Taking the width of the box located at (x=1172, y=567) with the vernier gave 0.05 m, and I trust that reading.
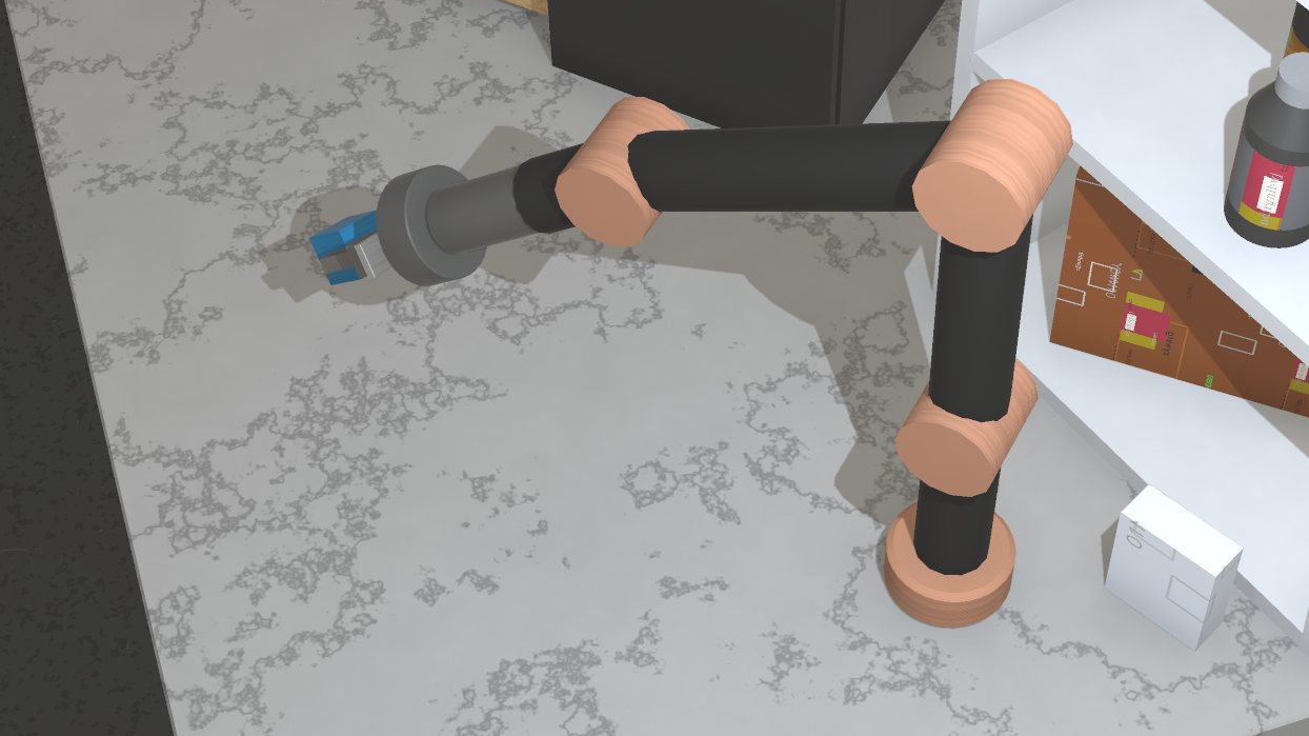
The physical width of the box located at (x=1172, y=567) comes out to 0.05 m.
